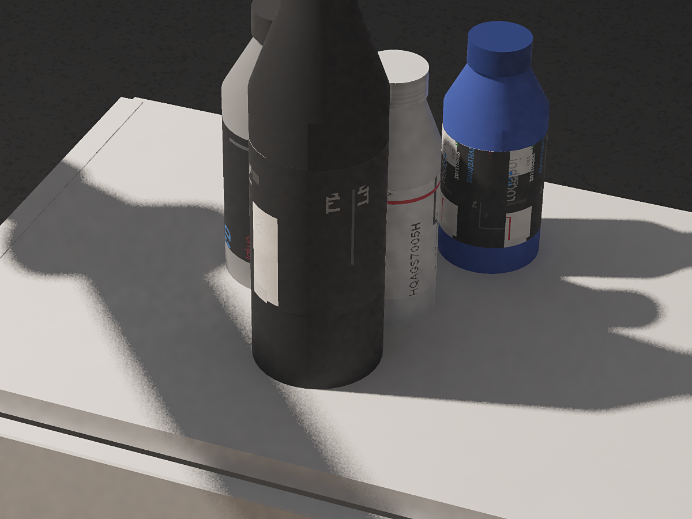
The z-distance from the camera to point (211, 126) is 1139 millimeters.
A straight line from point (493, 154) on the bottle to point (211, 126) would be 206 millimeters long.
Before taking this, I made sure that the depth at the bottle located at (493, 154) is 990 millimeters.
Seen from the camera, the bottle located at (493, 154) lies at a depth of 990 millimeters.
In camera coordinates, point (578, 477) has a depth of 904 millimeters.
